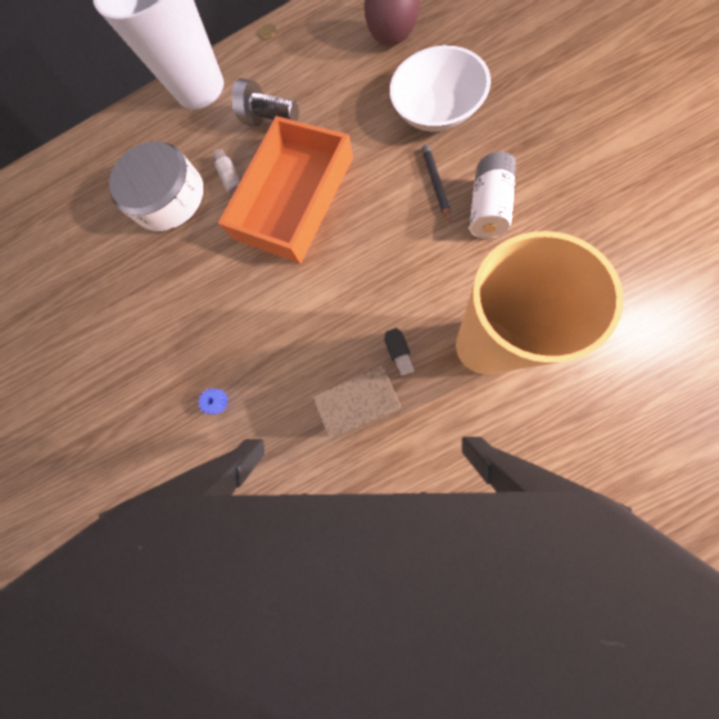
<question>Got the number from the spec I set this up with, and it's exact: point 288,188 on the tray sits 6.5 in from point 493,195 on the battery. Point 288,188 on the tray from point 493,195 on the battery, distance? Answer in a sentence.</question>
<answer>I get 6.5 in.</answer>
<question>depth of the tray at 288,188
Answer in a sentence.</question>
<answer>It's 10.2 in away.</answer>
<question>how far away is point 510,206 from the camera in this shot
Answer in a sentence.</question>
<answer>The depth is 8.2 in.</answer>
